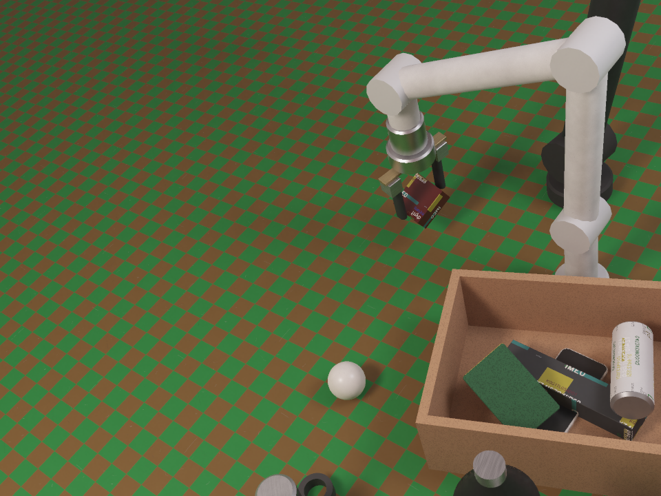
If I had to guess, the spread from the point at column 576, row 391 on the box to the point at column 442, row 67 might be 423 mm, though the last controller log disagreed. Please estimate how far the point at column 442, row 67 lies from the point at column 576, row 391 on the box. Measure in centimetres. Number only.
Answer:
47
